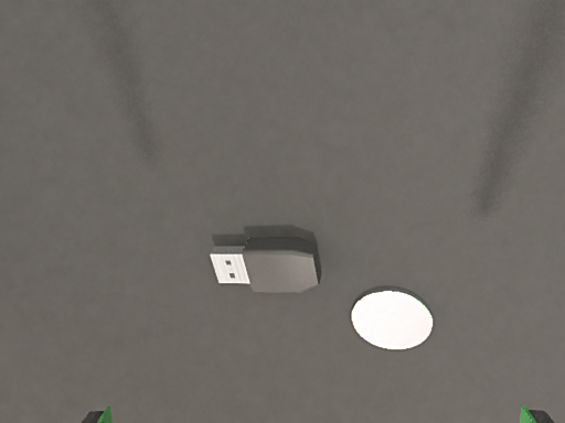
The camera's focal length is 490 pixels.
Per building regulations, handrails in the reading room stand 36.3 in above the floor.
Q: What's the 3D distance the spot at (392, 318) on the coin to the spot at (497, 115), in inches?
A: 2.8 in.
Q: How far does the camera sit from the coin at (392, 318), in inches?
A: 6.2 in.
